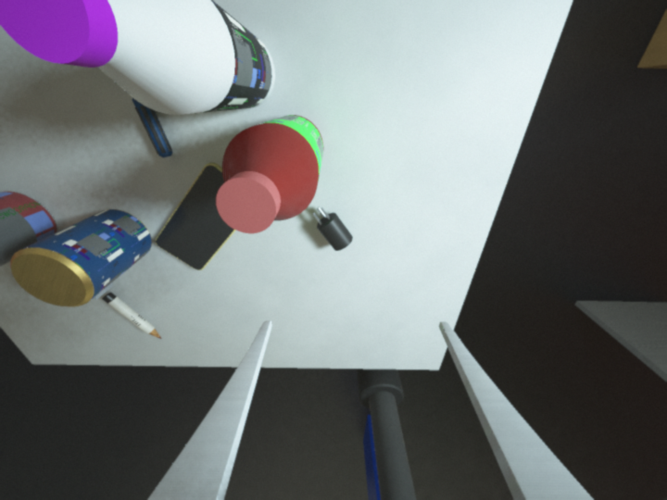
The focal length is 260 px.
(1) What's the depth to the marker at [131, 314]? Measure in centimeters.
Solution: 41.6 centimetres
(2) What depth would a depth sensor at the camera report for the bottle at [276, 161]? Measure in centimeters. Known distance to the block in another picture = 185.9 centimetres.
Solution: 15.2 centimetres
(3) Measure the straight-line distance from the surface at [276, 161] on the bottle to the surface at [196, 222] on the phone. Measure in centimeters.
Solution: 23.8 centimetres
